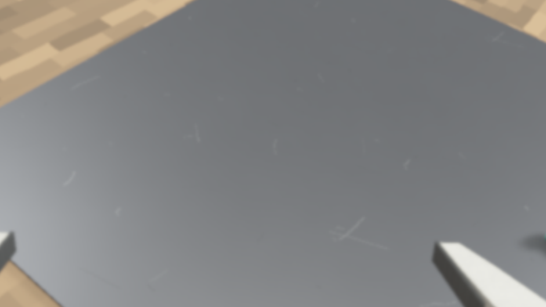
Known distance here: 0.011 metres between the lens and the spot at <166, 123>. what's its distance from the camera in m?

About 0.223 metres, going by the photo. Is 0.011 metres a typo?

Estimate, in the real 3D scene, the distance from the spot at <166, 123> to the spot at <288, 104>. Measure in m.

roughly 0.06 metres

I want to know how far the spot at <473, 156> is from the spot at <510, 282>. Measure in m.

roughly 0.149 metres

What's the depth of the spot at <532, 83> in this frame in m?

roughly 0.297 metres

